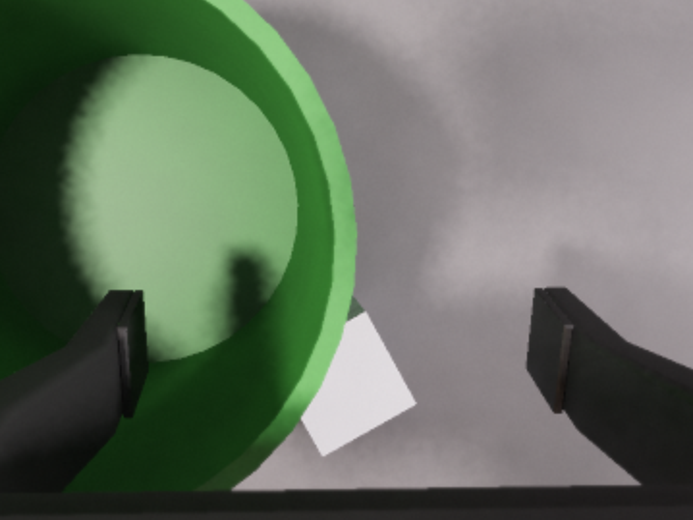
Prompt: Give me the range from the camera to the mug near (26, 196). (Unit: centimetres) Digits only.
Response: 18.9

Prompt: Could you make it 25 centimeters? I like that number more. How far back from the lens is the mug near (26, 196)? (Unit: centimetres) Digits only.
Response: 18.9

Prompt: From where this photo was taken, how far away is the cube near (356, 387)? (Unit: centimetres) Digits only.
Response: 18.2

